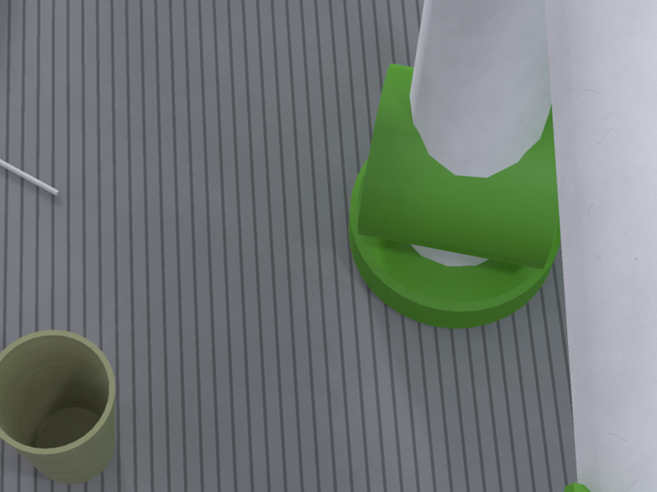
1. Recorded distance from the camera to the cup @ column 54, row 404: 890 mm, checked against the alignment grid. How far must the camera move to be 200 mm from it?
It works out to 690 mm.
